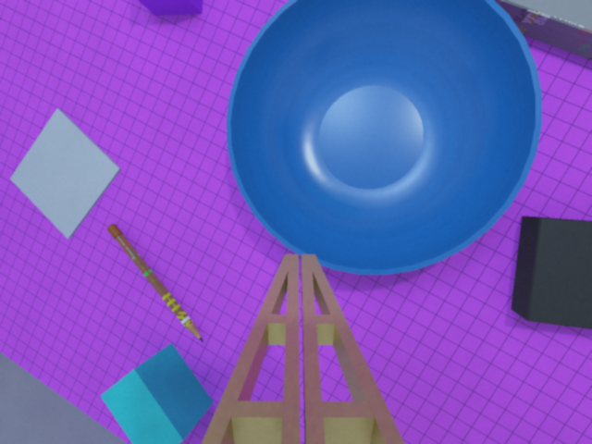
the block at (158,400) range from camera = 0.23 m
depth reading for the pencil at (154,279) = 0.268 m
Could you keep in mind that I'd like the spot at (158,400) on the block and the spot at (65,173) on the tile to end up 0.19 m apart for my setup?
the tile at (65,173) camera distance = 0.285 m
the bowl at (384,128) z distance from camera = 0.23 m
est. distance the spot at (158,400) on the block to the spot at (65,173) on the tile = 0.196 m
